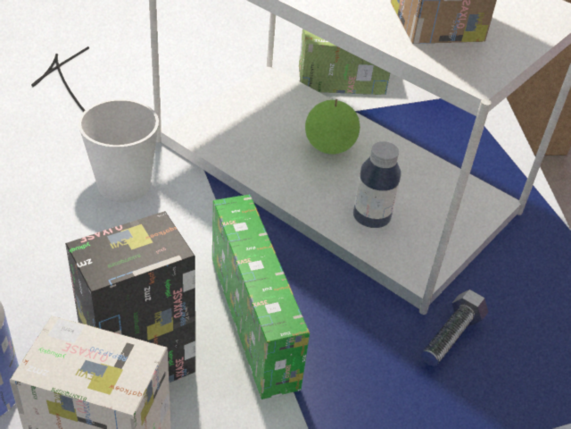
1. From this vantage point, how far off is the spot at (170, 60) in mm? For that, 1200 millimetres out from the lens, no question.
1200 millimetres
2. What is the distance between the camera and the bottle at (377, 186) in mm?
896 millimetres
